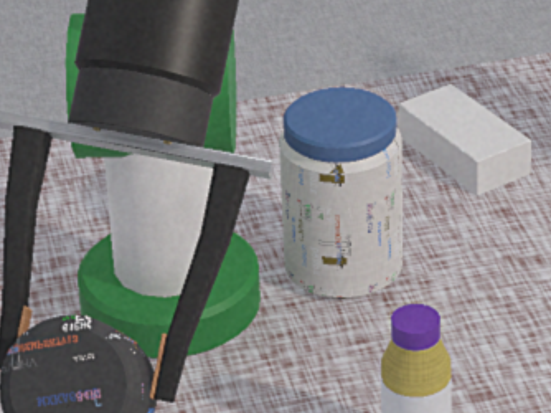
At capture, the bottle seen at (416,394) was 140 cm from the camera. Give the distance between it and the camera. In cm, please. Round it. 140 cm
